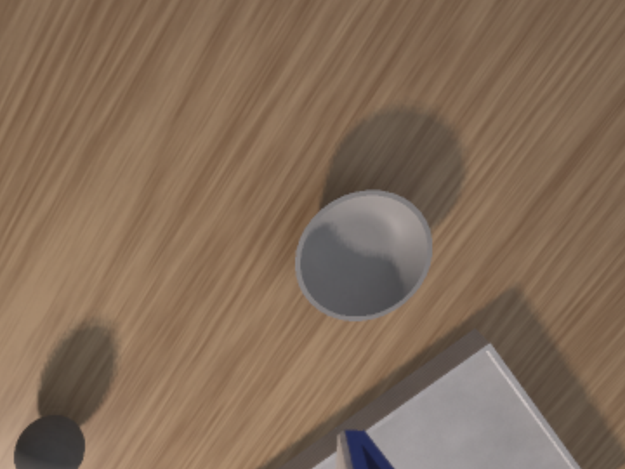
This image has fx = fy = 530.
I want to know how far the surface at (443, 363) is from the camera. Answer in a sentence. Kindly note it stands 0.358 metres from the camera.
Relative to the camera, the surface at (443, 363) sits at a depth of 0.358 metres.
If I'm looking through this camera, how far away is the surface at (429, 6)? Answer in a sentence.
The z-distance from the camera to the surface at (429, 6) is 0.283 metres.
